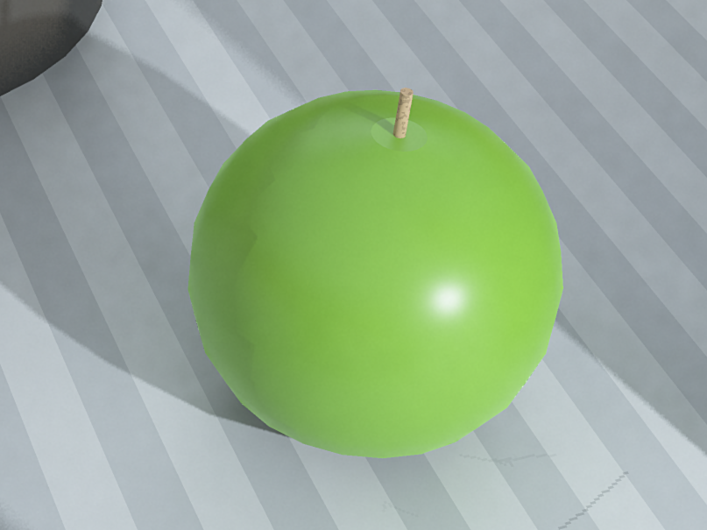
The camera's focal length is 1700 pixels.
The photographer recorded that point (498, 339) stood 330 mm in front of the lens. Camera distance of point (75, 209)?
419 mm from the camera.
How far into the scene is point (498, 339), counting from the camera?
330 mm from the camera.
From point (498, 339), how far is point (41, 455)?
Straight line: 100 mm.
